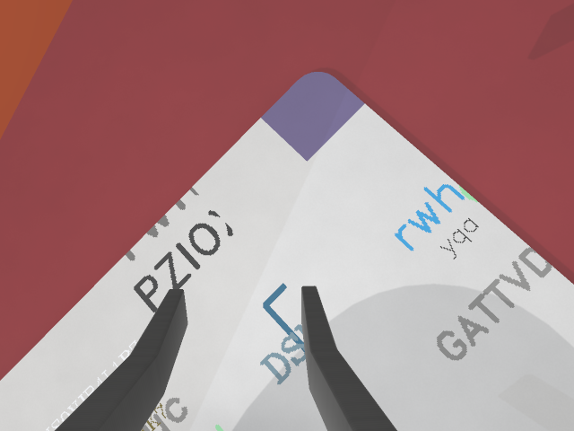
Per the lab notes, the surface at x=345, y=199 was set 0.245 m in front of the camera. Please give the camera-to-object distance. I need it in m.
0.245 m
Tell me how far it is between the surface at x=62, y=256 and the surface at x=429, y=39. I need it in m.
0.305 m
